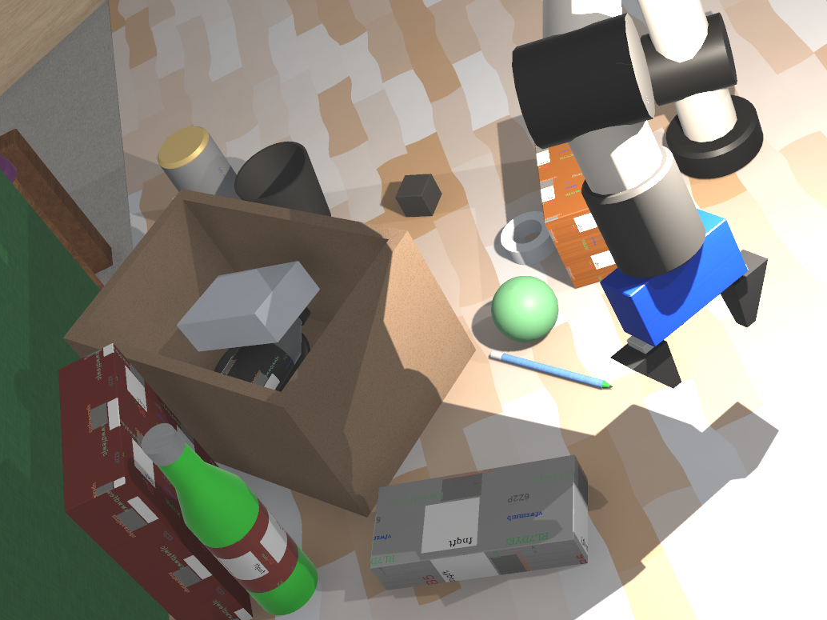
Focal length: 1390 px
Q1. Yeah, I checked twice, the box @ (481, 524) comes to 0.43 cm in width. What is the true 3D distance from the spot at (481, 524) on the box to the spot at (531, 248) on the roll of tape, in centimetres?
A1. 33.1 cm

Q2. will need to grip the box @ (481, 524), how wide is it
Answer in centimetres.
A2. It looks closer to 9.1 cm, so I'd double-check that 0.43 cm.

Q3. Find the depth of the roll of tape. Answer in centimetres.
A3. 136.4 cm

